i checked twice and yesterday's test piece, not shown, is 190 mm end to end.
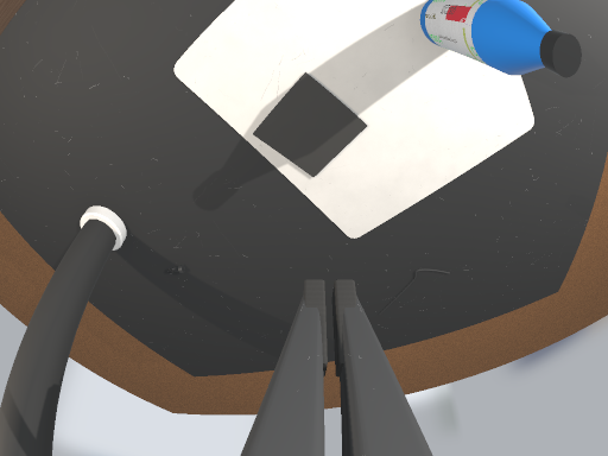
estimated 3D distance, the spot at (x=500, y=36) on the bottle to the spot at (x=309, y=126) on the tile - 240 mm.
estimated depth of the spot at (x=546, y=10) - 221 mm.
